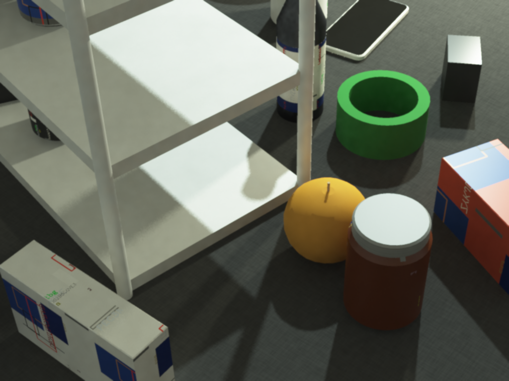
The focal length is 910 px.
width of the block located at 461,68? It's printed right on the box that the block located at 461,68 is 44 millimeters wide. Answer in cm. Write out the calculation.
Actual size = 4.4 cm (given)
So the width is 4.4 cm.
